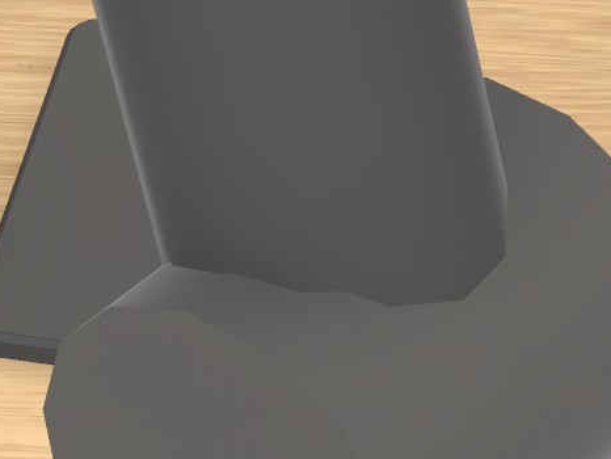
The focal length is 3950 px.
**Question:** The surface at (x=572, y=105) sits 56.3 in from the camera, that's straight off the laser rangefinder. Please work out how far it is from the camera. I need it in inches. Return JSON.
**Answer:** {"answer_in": 56.3}

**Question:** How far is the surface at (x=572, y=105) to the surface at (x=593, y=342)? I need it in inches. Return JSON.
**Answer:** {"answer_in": 16.1}

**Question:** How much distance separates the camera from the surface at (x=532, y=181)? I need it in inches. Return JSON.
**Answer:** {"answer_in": 40.8}

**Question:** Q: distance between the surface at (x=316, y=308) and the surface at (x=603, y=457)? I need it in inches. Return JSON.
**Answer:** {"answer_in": 4.3}

